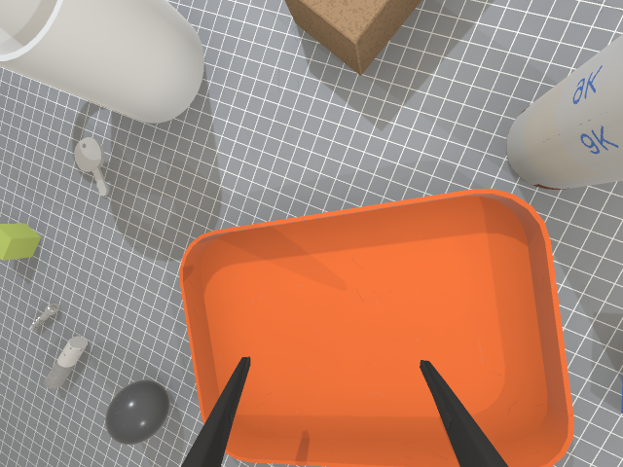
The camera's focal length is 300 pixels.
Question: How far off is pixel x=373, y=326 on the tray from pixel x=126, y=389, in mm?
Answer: Around 190 millimeters, point to point.

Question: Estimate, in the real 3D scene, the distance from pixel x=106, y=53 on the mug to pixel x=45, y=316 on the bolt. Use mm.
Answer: Somewhere around 240 millimeters.

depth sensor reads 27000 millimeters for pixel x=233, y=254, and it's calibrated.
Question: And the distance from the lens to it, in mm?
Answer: That 27000 millimeters doesn't fit this picture. I'd estimate 224 millimeters.

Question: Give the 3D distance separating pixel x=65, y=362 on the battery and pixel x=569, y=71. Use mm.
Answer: Around 419 millimeters.

